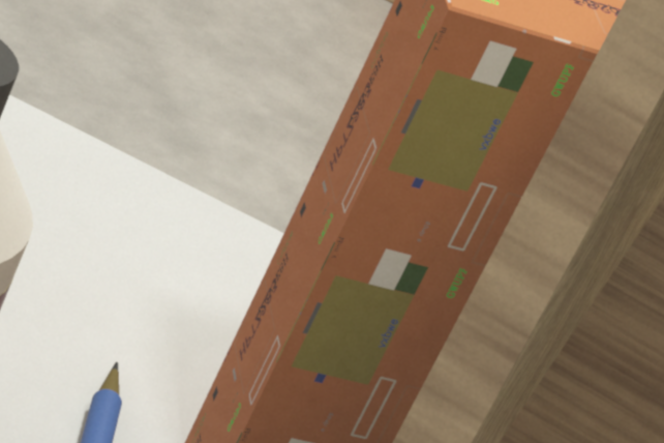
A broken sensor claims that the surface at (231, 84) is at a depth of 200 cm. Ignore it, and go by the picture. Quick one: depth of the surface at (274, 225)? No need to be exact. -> 232 cm.
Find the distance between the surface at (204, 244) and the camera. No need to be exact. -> 83 cm.
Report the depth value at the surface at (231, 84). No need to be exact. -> 250 cm.
